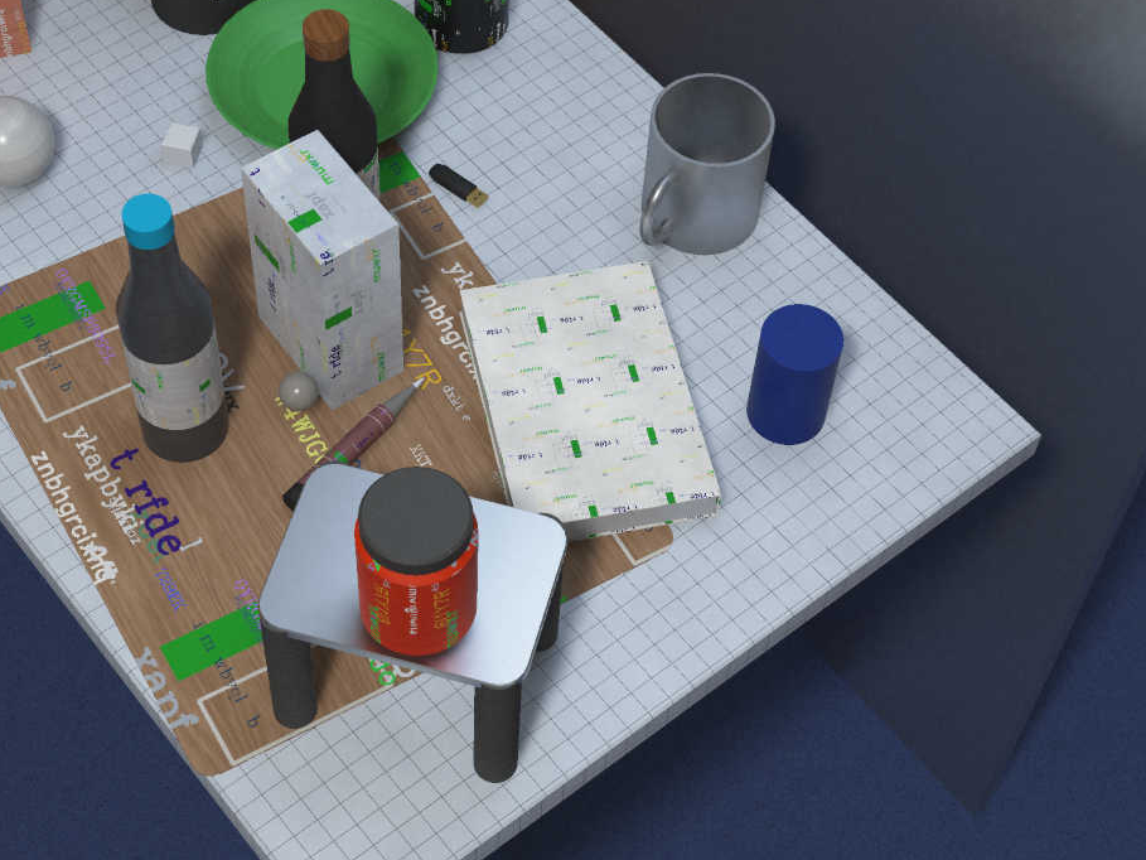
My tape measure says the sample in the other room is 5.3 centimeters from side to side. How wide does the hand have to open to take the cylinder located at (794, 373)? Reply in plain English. In reality, the cylinder located at (794, 373) is 5 centimeters wide.
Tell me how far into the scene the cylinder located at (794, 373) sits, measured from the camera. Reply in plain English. The camera depth at the cylinder located at (794, 373) is 146 centimeters.
